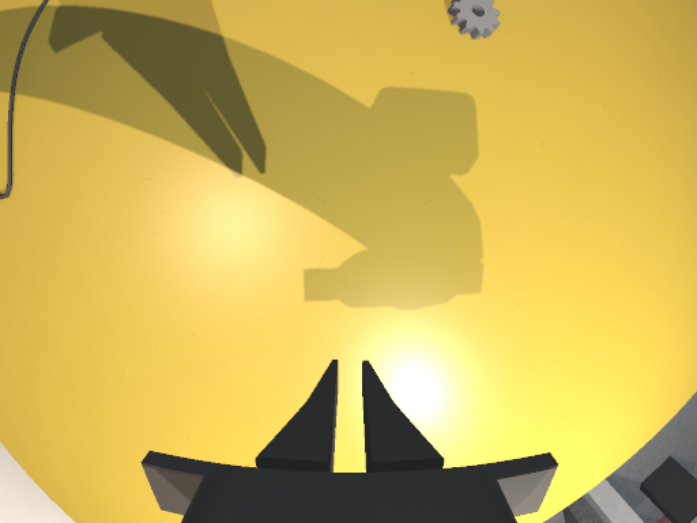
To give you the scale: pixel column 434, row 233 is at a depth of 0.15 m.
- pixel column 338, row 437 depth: 0.169 m
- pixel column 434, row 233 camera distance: 0.15 m
